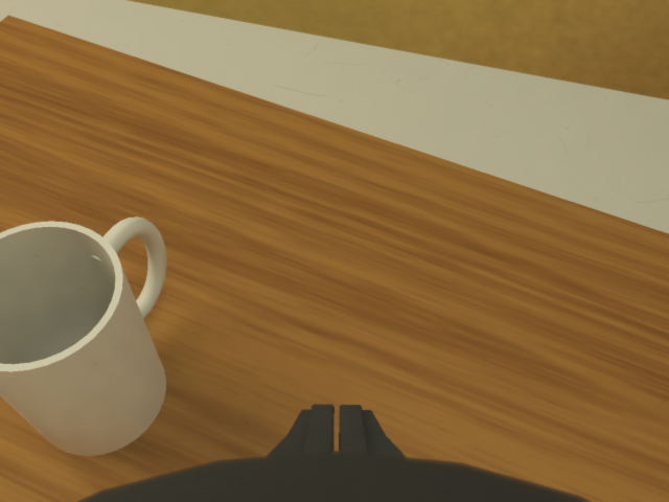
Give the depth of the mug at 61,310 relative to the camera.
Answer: about 31.8 cm
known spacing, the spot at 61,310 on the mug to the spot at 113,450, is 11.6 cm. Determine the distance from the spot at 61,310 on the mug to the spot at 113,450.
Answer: 11.6 cm
